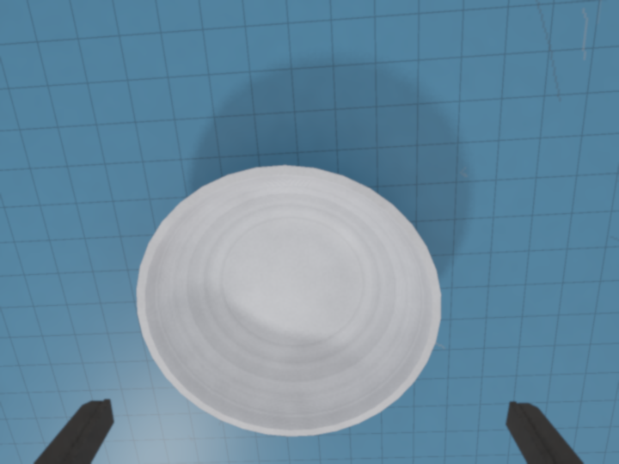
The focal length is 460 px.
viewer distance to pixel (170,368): 18.2 cm
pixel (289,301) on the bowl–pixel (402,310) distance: 4.8 cm
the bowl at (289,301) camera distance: 19.8 cm
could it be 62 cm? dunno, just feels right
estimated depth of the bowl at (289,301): 19.8 cm
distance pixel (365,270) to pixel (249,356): 6.4 cm
